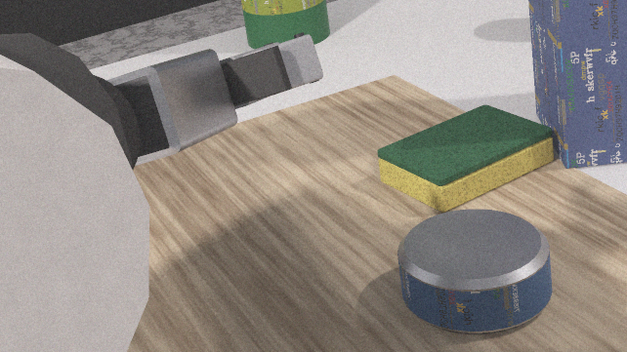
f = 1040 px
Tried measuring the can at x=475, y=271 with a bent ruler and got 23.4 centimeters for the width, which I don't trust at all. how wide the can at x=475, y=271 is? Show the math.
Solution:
Depth ≈ 57.7 cm
Edge pixels: (401, 276), (550, 266)
Span in the image = √((550 − 401)² + (276 − 266)²) = 149 px
Physical span = depth × span in the image / focal length = 57.7 × 149 / 1040 = 8.3 cm
